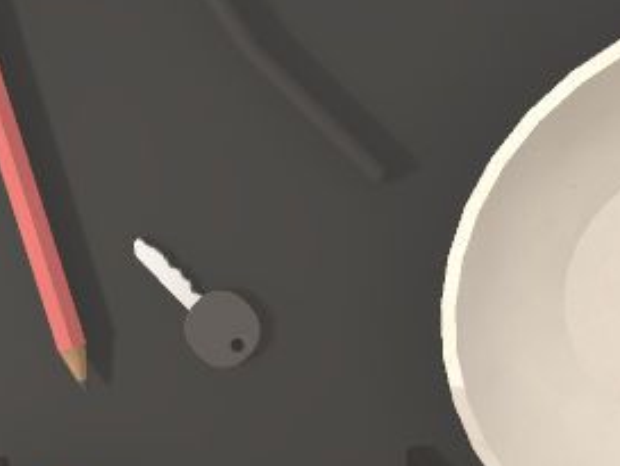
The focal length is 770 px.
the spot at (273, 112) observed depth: 21 cm
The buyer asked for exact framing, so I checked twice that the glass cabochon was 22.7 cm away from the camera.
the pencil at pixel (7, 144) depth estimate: 21.2 cm
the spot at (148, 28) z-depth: 21.3 cm
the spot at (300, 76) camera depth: 20.8 cm
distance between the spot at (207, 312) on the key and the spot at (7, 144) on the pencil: 7.4 cm
